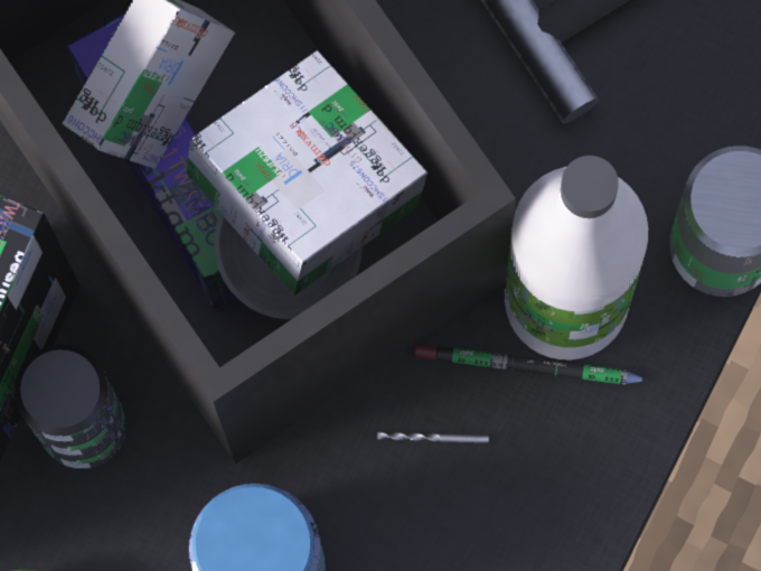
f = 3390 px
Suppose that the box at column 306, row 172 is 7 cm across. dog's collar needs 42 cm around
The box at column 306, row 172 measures 7 cm across.
